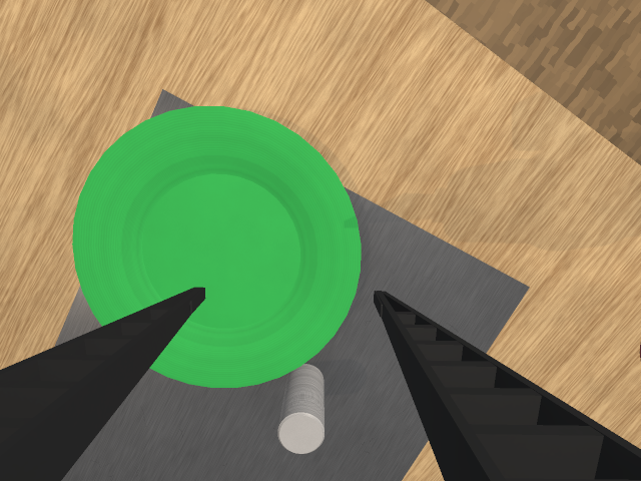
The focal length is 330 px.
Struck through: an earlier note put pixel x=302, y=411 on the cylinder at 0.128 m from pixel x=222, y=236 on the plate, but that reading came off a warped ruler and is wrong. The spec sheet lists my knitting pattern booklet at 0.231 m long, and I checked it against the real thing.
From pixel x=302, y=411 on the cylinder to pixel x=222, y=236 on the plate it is 0.136 m.
